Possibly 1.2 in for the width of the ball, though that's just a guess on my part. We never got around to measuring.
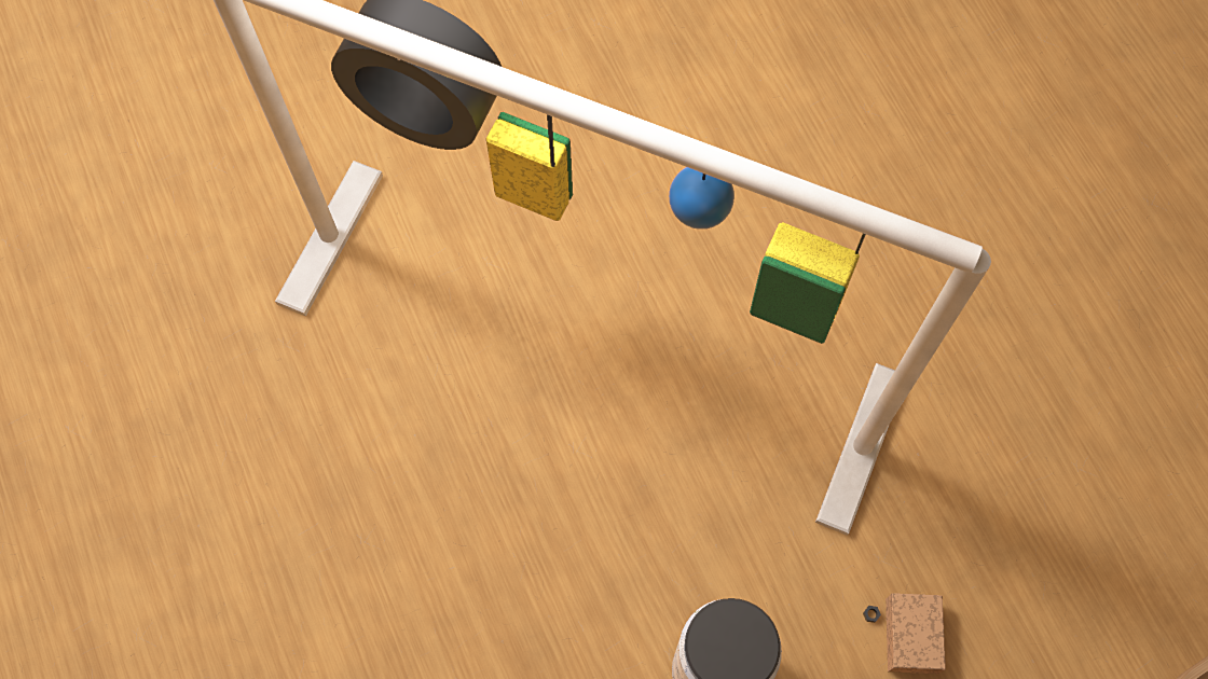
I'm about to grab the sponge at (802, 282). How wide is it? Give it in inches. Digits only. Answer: 2.3
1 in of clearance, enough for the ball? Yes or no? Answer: No
